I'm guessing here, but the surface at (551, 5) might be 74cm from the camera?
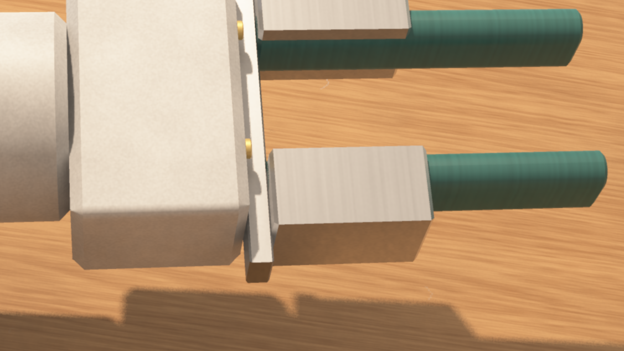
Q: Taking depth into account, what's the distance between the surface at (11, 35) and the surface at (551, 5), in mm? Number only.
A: 307
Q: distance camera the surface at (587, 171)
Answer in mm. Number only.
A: 424
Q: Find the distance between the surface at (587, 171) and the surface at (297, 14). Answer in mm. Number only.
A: 85
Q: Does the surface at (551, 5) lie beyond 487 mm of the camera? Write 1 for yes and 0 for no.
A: 1
